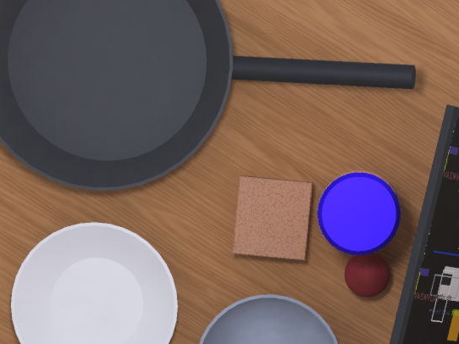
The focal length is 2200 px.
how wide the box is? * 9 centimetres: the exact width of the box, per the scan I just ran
9 centimetres.
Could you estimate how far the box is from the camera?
275 centimetres.
